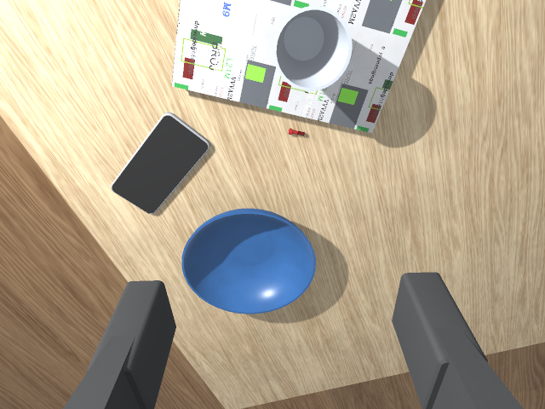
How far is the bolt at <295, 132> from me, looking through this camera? 454 millimeters
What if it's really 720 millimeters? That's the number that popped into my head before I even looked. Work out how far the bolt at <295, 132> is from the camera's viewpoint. 454 millimeters
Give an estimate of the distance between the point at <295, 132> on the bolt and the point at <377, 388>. 1831 millimeters
